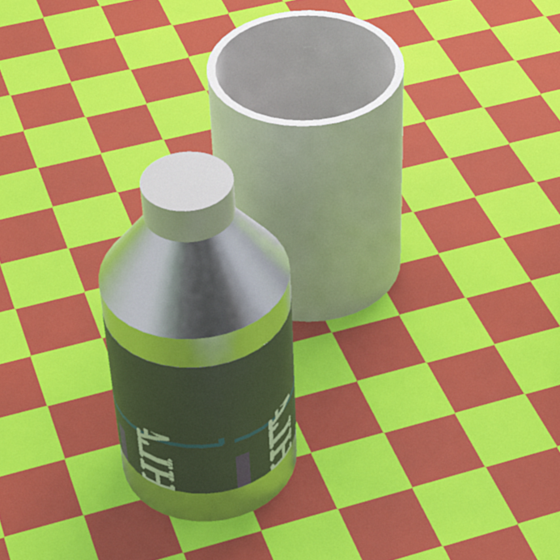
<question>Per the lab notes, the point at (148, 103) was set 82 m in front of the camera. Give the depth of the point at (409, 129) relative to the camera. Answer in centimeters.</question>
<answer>80.3 centimeters</answer>
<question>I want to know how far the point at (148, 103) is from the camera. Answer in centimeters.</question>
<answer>About 82.4 centimeters, going by the photo. Is 82 m a typo?</answer>
